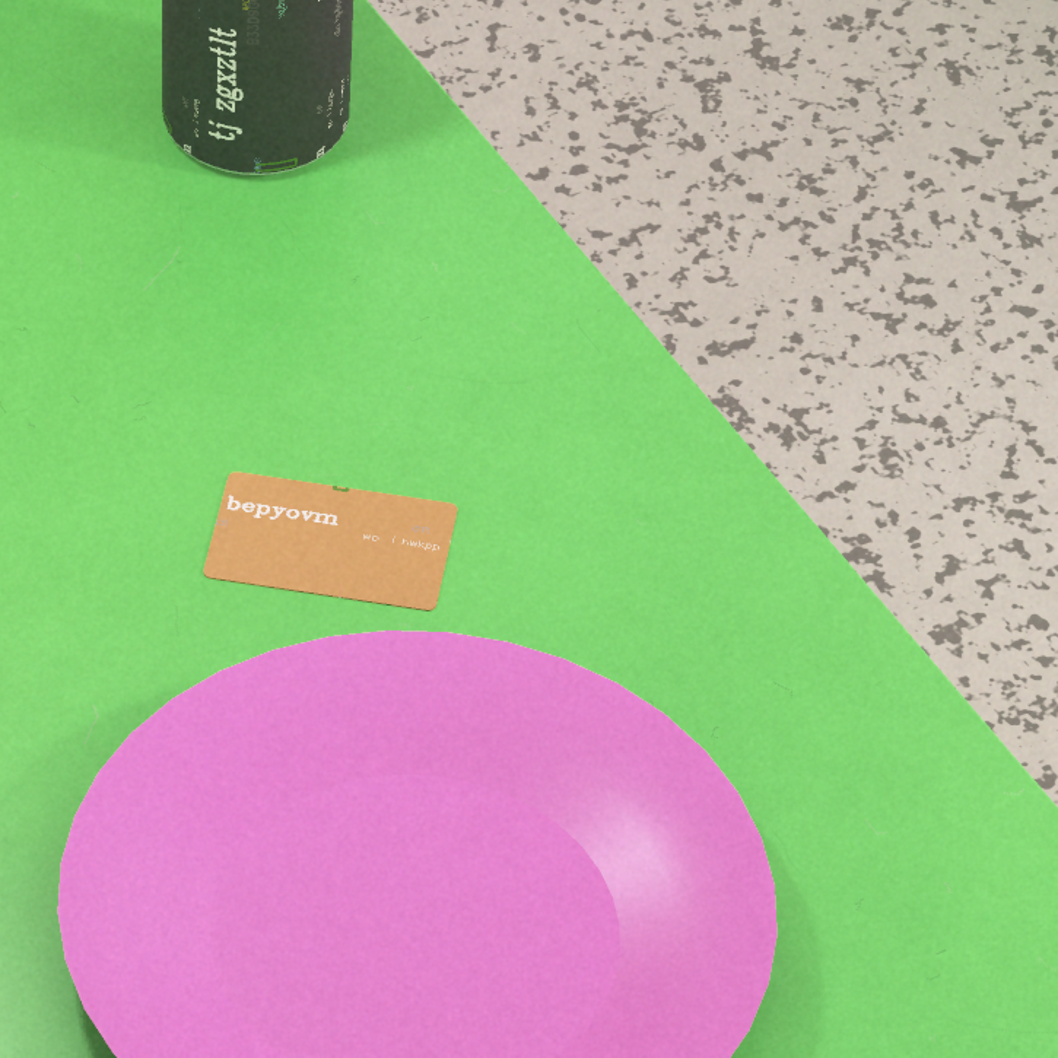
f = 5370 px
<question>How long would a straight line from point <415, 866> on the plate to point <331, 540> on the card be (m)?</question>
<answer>Roughly 0.16 m</answer>
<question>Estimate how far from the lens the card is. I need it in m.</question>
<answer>Roughly 1.97 m</answer>
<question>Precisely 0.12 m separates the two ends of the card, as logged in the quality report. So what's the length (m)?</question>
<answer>0.12 m</answer>
